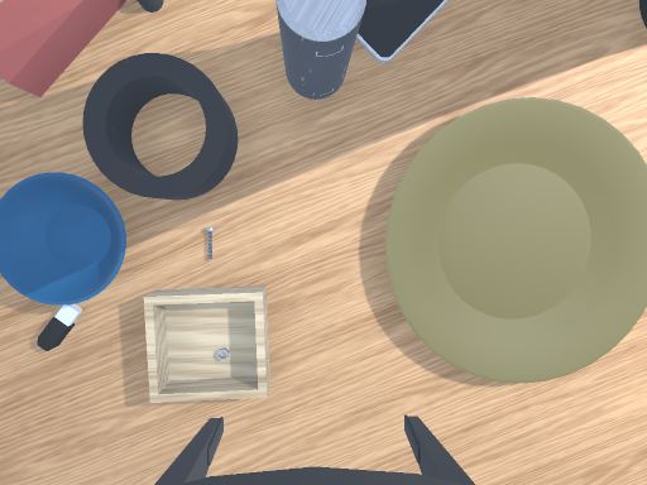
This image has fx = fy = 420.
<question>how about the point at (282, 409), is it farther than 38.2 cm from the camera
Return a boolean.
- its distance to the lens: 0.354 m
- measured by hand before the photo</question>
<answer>False</answer>
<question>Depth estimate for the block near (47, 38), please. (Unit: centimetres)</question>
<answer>29.1</answer>
